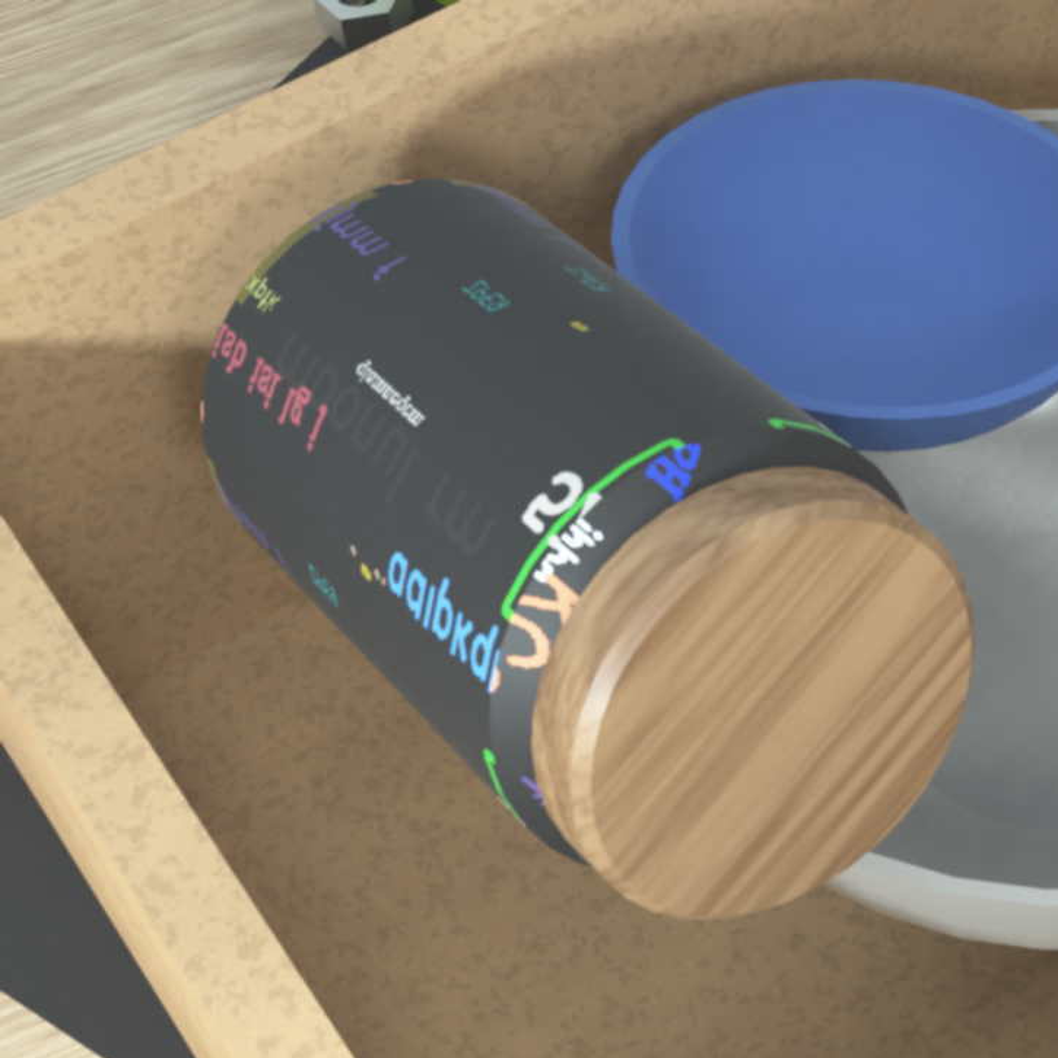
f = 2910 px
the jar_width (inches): 2.8
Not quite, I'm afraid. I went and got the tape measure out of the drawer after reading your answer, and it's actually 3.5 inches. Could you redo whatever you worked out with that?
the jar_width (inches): 3.5
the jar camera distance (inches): 19.8
